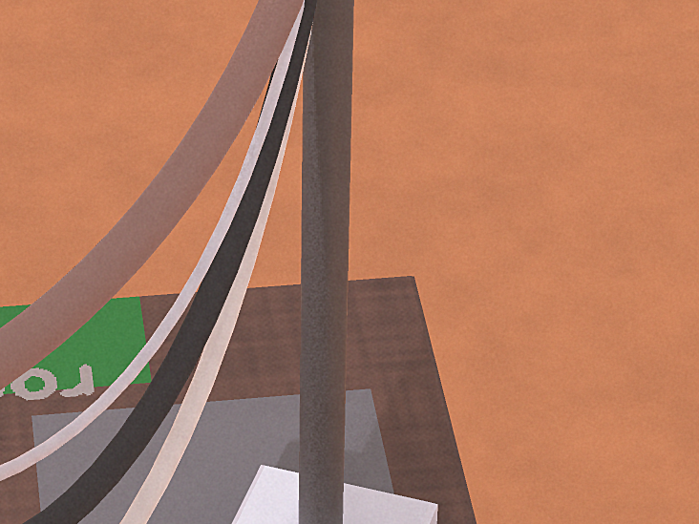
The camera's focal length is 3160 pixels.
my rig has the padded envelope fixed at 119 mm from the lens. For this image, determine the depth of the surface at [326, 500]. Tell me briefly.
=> Approximately 947 mm.
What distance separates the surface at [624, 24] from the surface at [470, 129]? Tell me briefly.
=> Looks like 178 mm.
